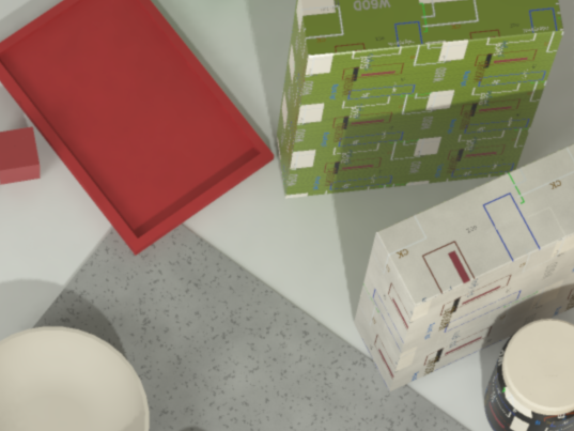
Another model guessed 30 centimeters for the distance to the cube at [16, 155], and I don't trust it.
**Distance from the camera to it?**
260 centimeters.

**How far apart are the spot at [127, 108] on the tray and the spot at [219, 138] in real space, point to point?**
8 centimeters.

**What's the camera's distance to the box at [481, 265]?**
239 centimeters.

